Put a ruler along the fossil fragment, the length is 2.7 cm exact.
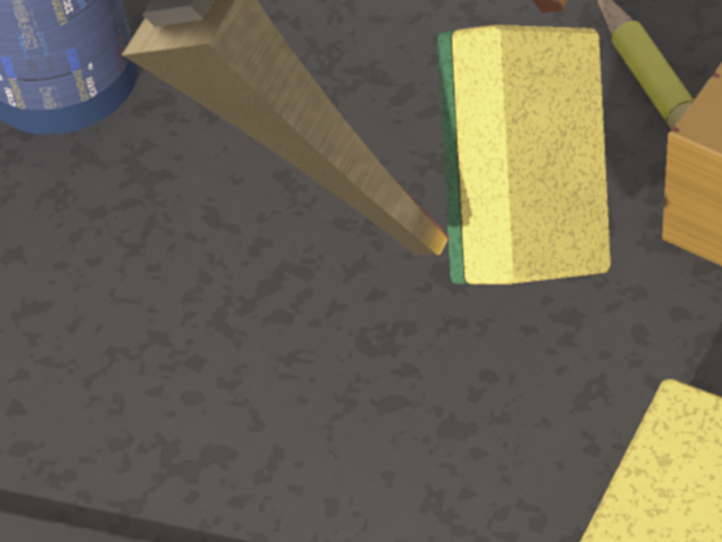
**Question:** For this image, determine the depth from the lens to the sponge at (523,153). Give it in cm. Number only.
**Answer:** 63.9

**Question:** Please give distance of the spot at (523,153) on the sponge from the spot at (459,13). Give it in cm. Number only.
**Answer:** 20.5

